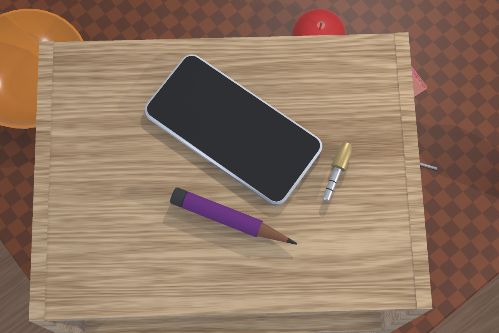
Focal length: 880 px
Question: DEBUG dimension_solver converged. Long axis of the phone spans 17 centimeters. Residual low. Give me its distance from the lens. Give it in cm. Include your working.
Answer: Physical span = 17.0 cm (from the question)
Edge pixels: (165, 80), (302, 177)
Span in the image = sqrt((302 - 165)^2 + (177 - 80)^2) = 168 px
Distance from the camera = focal length * physical span / span in the image = 880 * 17.0 / 168 = 89.0 cm
